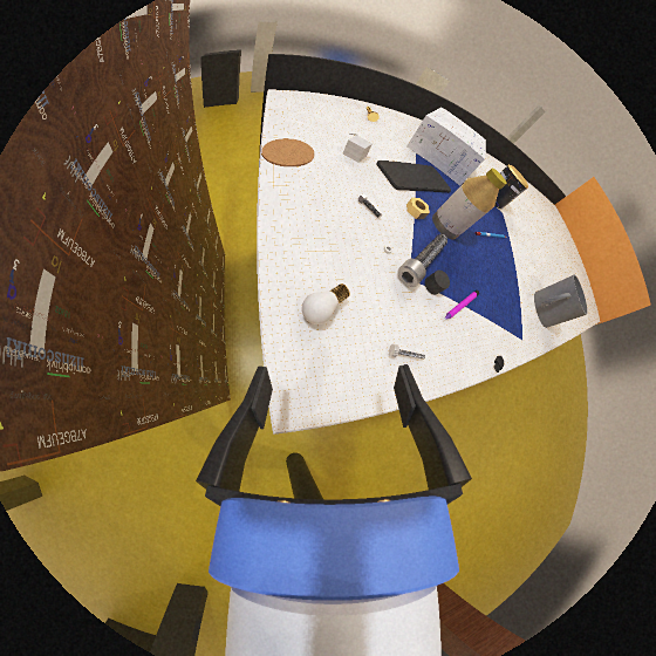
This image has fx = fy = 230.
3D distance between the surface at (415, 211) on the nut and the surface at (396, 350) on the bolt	8.8 in
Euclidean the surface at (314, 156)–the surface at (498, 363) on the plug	17.3 in
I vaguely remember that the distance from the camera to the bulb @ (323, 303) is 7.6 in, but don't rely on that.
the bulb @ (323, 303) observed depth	8.3 in
